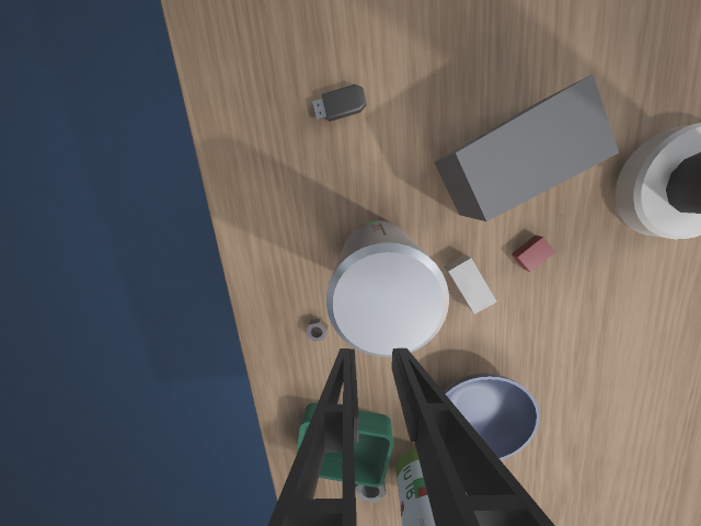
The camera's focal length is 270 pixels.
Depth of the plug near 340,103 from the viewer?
around 22.3 cm
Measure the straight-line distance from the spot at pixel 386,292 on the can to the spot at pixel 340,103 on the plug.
around 16.8 cm
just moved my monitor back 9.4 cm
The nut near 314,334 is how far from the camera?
around 28.1 cm
